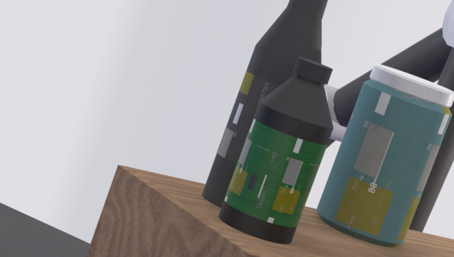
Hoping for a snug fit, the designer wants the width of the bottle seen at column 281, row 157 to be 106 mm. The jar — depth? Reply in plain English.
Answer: That's 1267 mm.
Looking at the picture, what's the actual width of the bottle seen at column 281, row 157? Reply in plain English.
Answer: It's about 62 mm across.
